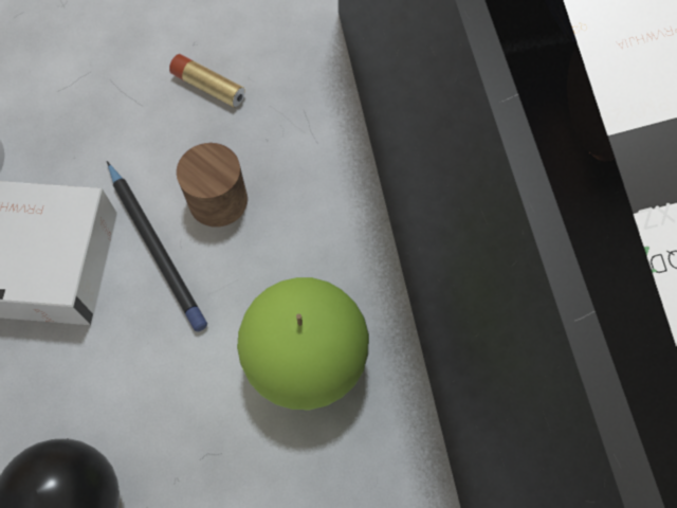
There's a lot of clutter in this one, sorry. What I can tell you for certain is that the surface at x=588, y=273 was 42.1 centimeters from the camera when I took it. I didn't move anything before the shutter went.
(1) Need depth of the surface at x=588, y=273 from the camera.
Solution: 42.1 centimeters
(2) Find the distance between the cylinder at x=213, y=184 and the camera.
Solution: approximately 40.9 centimeters
